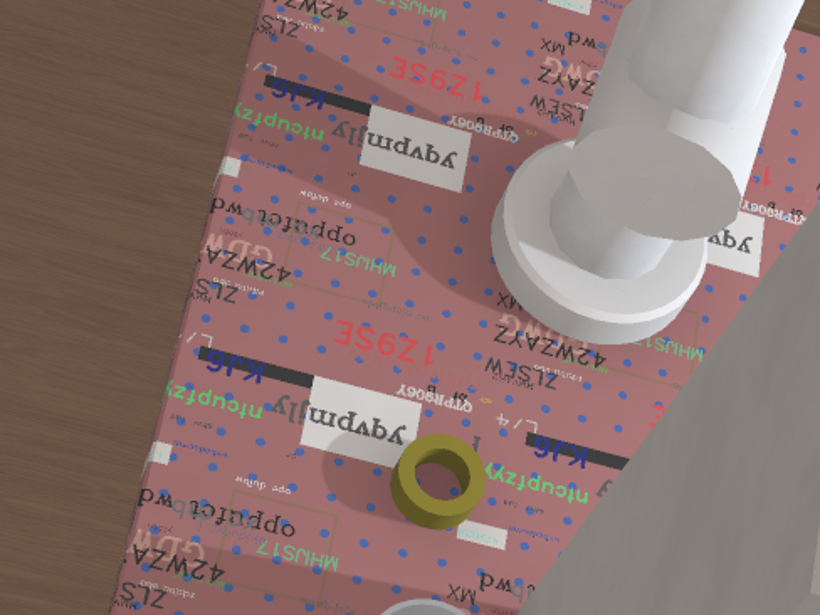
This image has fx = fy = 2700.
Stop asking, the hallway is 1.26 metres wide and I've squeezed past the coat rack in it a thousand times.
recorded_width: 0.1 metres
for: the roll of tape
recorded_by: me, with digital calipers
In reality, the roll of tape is 0.1 metres wide.
